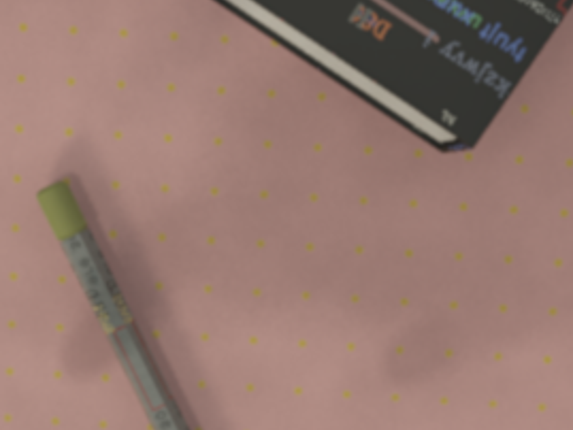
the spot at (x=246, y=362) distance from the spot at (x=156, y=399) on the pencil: 2.6 centimetres
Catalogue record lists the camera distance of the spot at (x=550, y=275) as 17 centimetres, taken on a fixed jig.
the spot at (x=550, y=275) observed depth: 17 centimetres
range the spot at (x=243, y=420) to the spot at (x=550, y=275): 8.9 centimetres
